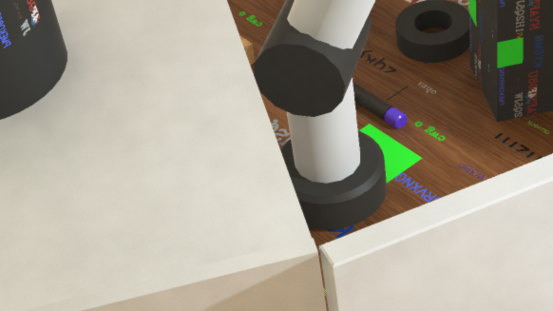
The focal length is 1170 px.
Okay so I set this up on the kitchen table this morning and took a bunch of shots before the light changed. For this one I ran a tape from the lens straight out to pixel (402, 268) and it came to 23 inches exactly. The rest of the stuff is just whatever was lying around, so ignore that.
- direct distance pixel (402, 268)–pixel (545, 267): 4 inches
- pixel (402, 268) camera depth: 23 inches
